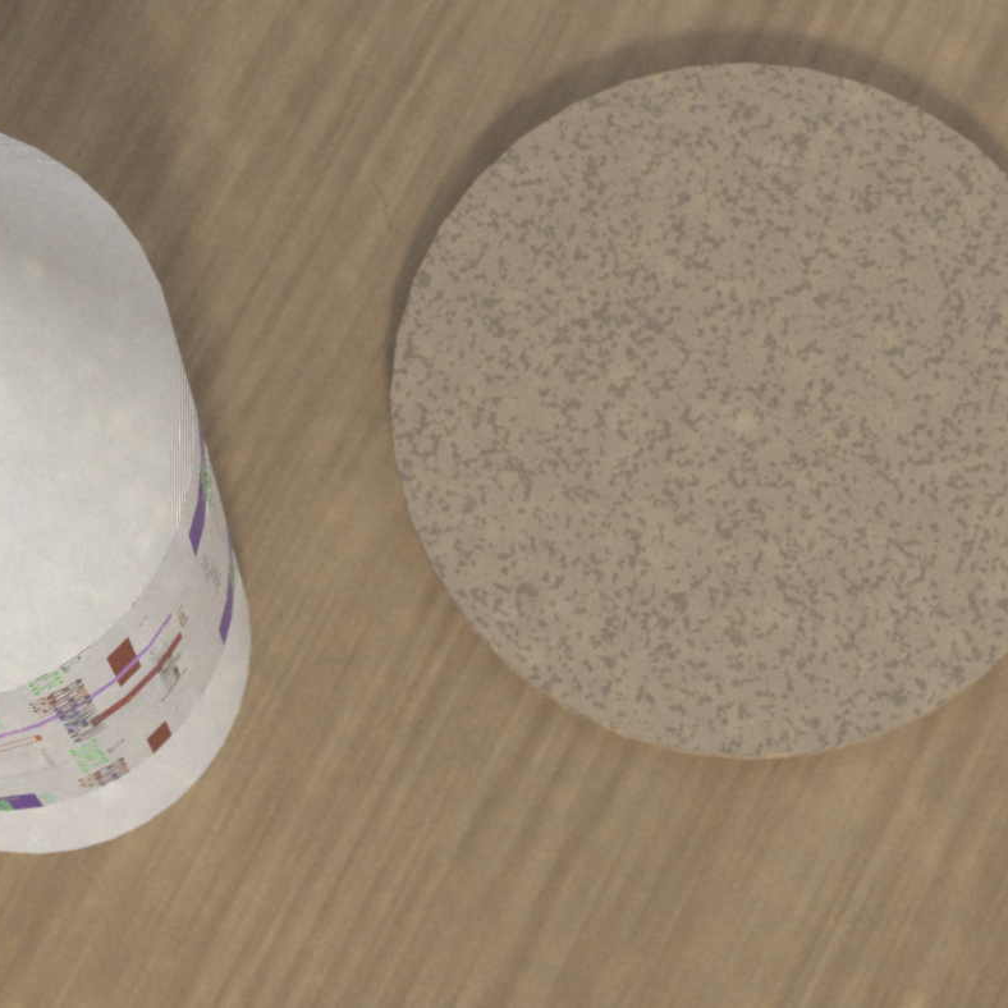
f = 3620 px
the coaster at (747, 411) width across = 0.102 m
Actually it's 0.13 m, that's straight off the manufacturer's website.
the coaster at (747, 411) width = 0.13 m
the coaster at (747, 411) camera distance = 0.66 m
